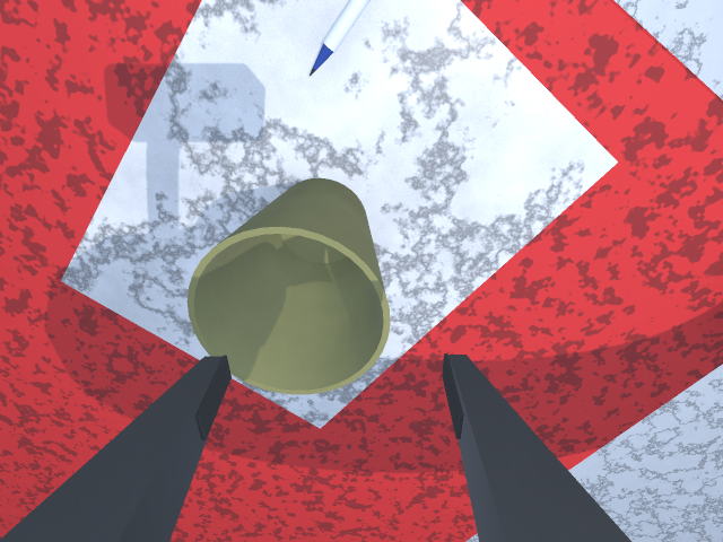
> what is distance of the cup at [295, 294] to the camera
about 0.266 m
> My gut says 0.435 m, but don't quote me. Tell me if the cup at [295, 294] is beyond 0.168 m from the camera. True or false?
true
